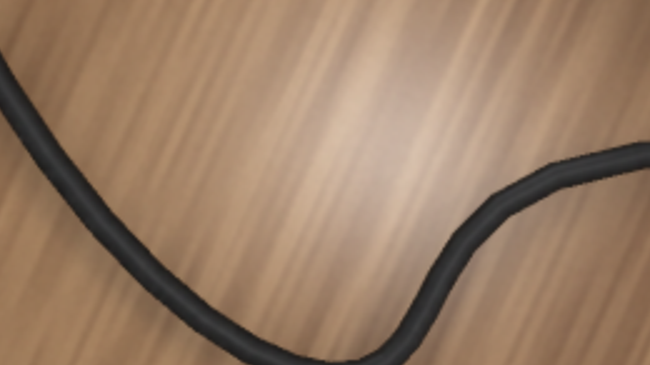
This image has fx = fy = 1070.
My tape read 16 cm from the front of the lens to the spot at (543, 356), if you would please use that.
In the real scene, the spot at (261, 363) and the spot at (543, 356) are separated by 4.3 cm, point to point.
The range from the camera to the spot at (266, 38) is 15.9 cm.
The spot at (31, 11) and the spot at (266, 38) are 3.3 cm apart.
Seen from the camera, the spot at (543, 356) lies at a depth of 16 cm.
